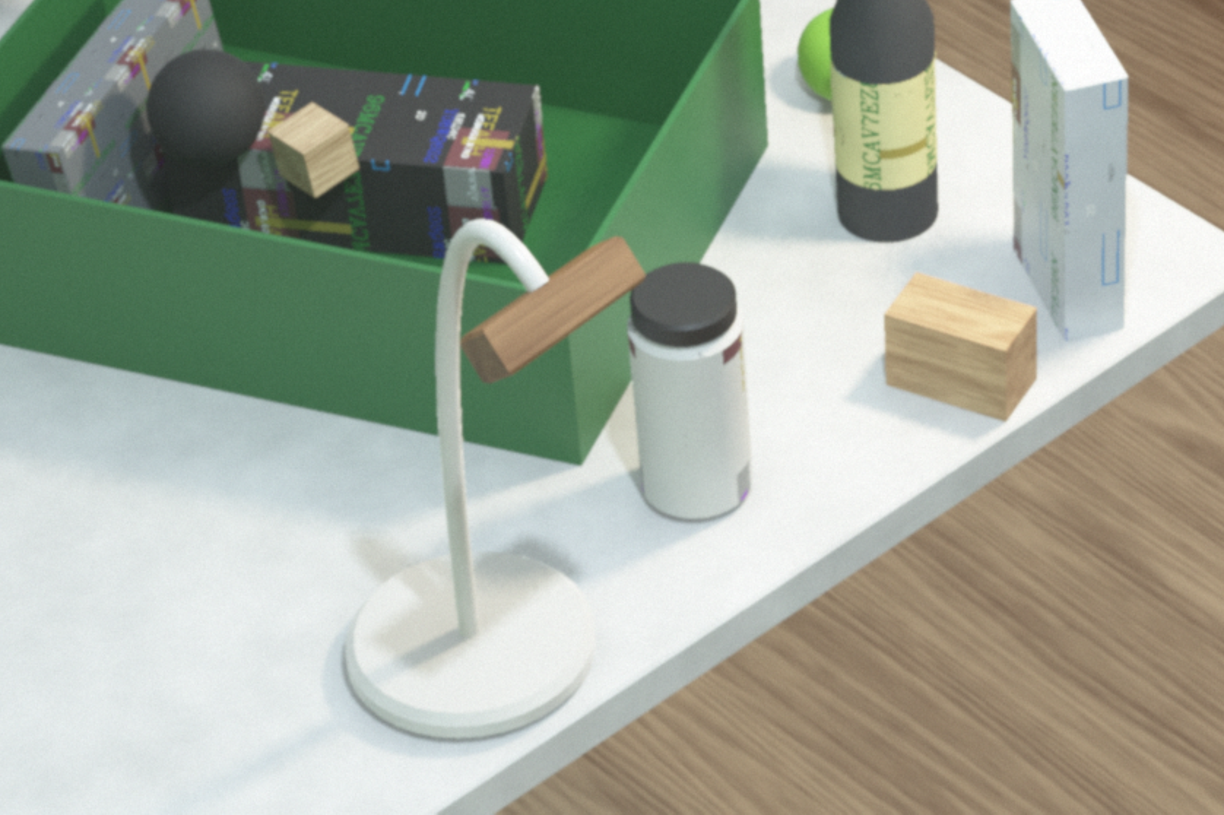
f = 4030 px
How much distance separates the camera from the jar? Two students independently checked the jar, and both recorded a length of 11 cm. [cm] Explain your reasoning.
Actual span = 11.0 cm (as stated)
Endpoints: (681, 263), (697, 517)
Span in pixels = sqrt((697 - 681)**2 + (517 - 263)**2) = 255 px
Distance from the camera = focal length * actual span / span in pixels = 4030 * 11.0 / 255 = 173.8 cm
